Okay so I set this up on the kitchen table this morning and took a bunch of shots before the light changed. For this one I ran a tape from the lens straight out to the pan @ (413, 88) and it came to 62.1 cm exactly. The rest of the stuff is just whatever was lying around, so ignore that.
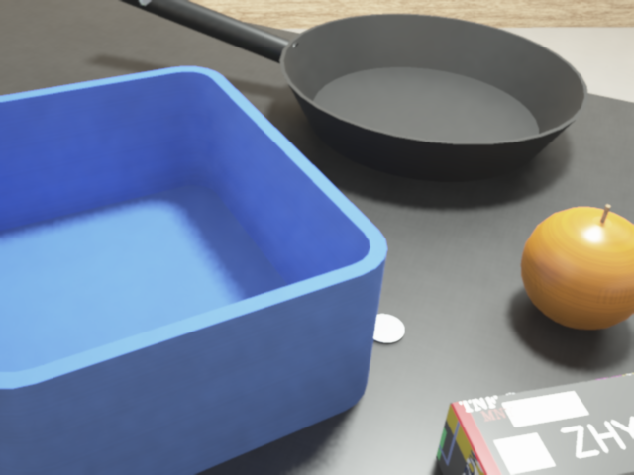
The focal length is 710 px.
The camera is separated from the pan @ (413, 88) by 62.1 cm.
